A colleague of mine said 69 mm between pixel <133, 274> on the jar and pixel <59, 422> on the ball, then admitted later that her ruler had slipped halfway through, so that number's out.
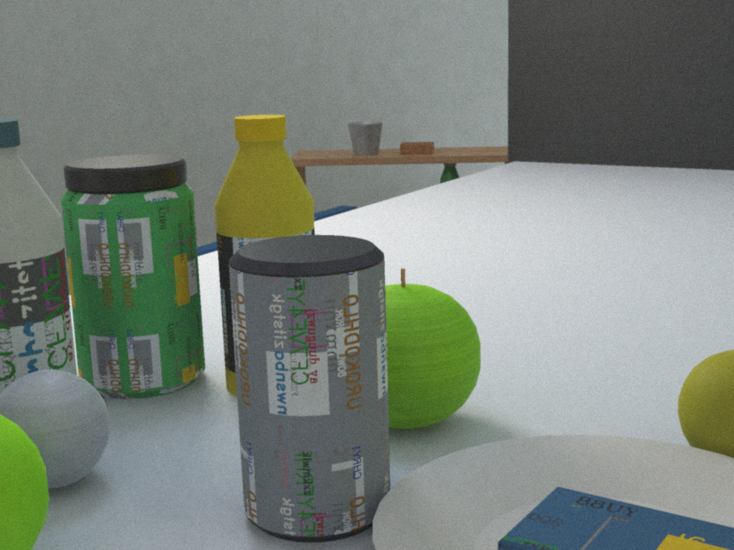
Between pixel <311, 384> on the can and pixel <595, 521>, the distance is 168 mm.
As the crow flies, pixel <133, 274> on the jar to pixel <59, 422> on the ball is 140 mm.
